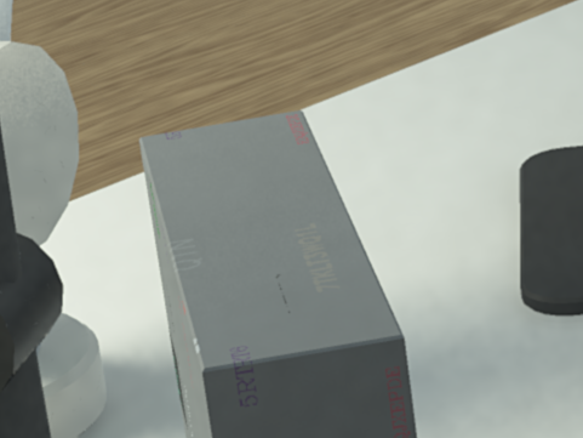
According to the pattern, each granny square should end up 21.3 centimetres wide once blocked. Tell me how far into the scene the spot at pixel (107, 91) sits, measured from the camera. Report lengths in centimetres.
397.4 centimetres
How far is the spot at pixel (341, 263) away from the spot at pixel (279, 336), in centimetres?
4.9 centimetres
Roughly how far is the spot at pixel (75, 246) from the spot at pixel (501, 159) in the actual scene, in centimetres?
25.4 centimetres
